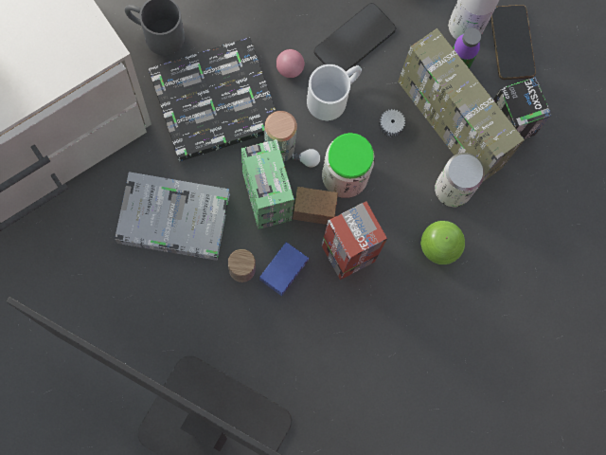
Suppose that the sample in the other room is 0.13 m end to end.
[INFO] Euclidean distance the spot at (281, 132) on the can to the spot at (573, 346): 0.62 m.
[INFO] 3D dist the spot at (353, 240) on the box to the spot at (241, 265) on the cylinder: 0.22 m.
